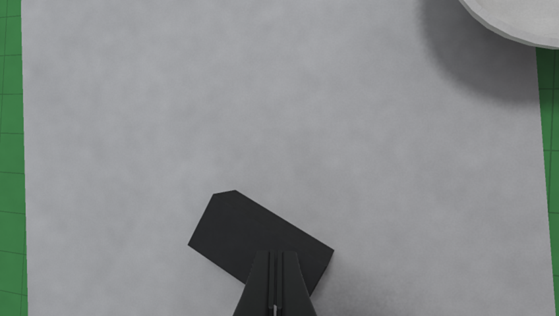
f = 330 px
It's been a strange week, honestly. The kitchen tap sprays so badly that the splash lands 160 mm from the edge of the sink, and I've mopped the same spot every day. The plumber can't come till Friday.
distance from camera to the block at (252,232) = 156 mm
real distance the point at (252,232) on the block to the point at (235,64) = 96 mm
